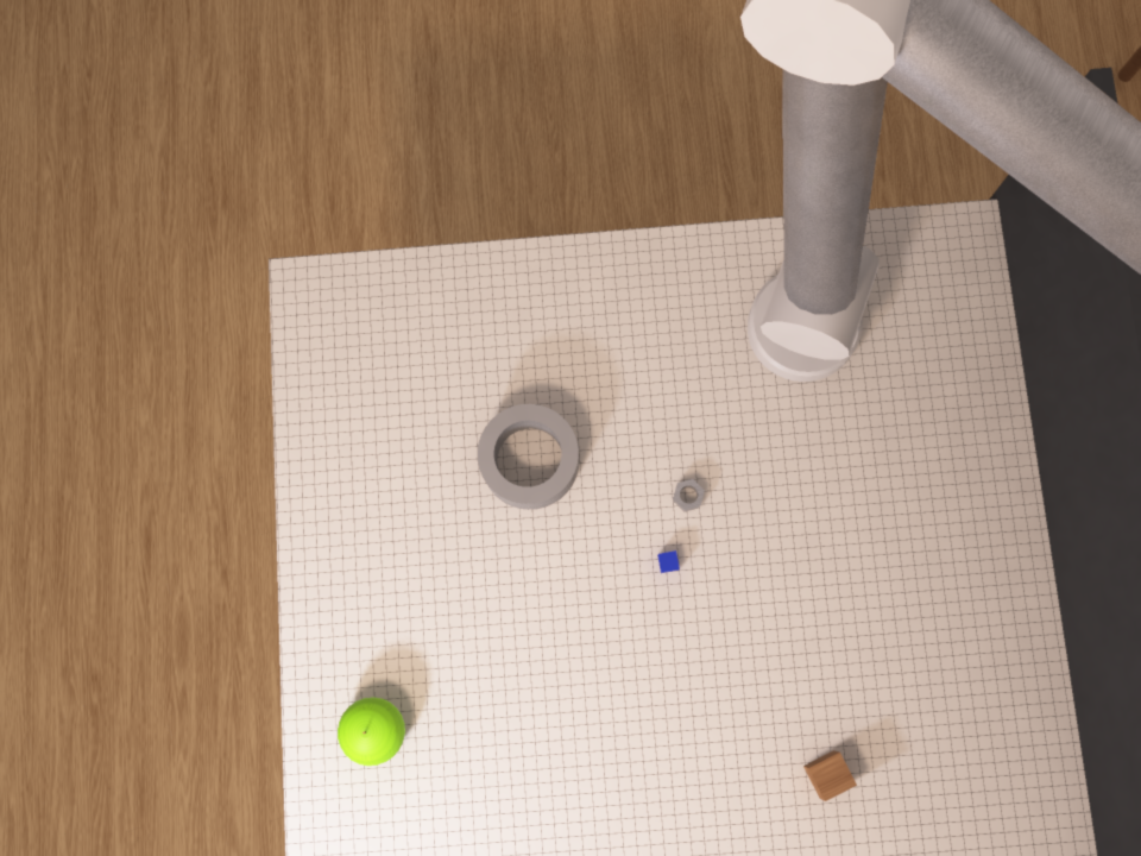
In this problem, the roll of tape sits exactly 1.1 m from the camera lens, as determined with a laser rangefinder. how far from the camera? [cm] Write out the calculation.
Distance = 110.0 cm (given)
So the depth is 110.0 cm.
